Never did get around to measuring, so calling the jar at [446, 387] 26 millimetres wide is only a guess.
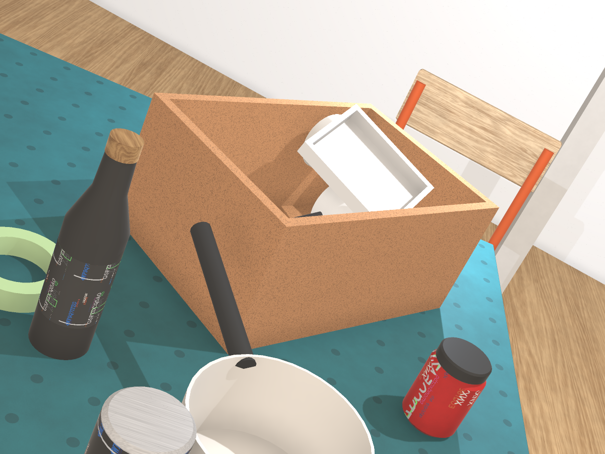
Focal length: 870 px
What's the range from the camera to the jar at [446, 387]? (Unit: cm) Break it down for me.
Physical span ≈ 6.5 cm
Opposite edges: (420, 370), (472, 404)
Apparent span = sqrt((472 - 420)^2 + (404 - 370)^2) = 62 px
Depth = focal length * physical span / apparent span = 870 * 6.5 / 62 = 91.2 cm
